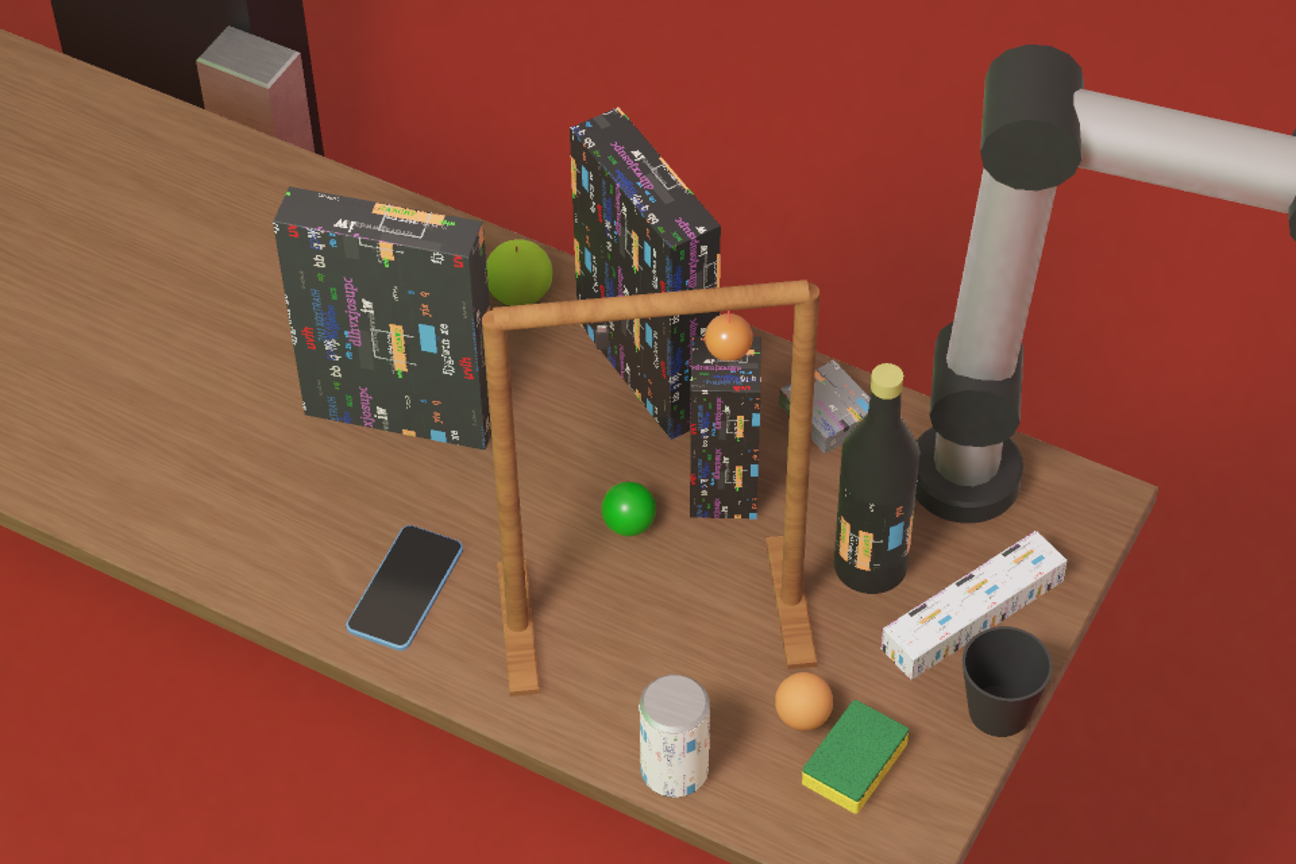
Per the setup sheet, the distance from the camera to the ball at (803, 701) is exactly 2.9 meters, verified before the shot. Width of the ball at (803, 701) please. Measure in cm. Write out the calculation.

Depth = 290.0 cm (as stated)
Edges: (775, 701), (832, 701)
Size in the image = 832 - 775 = 57 px
Focal length ≈ 2790 px
Physical size = depth × size in the image / focal length = 290.0 × 57 / 2790 = 5.9 cm
